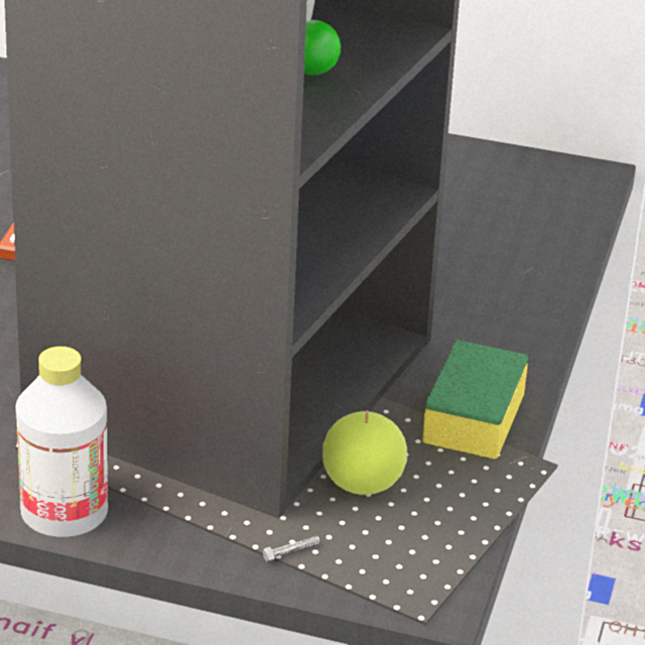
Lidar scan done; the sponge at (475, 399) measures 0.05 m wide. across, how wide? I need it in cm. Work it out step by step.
True size = 5.0 cm (as stated)
Answer: 5.0 cm
